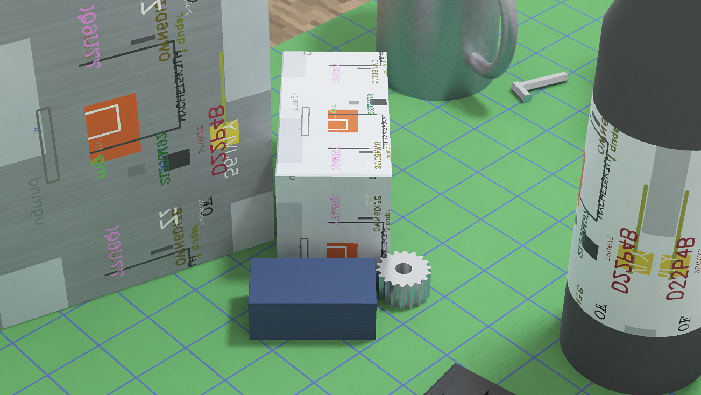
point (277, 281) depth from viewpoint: 0.746 meters.
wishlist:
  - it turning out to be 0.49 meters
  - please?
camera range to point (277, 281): 0.746 meters.
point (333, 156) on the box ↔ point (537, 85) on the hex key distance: 0.216 meters.
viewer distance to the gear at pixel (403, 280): 0.762 meters.
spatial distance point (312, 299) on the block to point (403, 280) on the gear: 0.054 meters.
